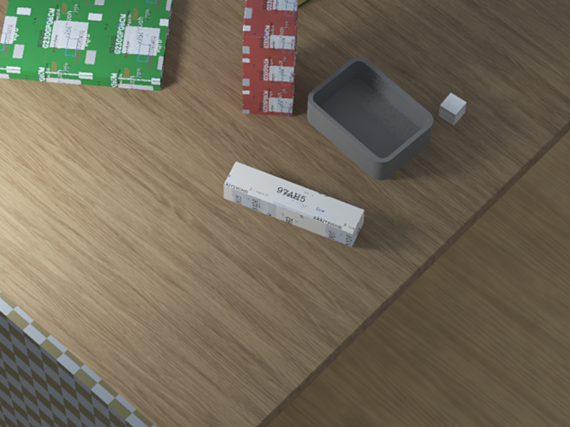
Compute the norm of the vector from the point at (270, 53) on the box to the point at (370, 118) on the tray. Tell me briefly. Approximately 21 centimeters.
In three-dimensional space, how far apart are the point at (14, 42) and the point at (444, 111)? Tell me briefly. They're about 64 centimeters apart.
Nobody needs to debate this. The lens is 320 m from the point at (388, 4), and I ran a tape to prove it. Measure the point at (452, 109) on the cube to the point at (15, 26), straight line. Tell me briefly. That's roughly 66 centimeters.
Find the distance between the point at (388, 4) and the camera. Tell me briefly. It looks closer to 318 centimeters, so I'd double-check that 320 m.
